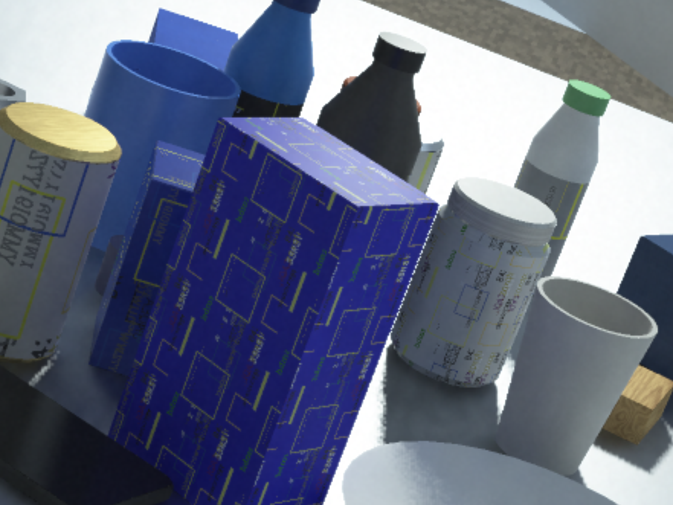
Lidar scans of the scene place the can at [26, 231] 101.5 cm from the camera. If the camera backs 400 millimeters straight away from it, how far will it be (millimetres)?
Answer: 1415 millimeters
